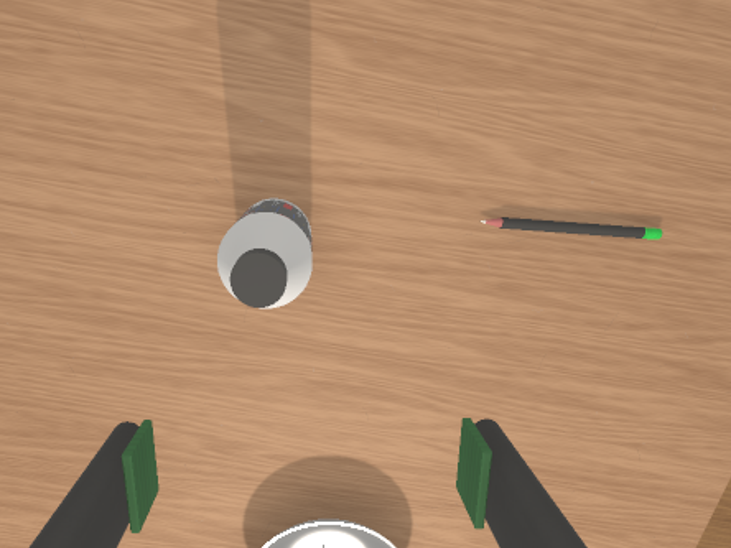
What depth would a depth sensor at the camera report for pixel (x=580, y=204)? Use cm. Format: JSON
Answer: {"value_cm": 44.1}
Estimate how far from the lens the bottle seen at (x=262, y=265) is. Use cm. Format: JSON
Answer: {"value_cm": 27.8}
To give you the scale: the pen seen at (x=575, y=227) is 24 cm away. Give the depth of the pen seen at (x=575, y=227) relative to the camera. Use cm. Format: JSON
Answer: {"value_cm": 24}
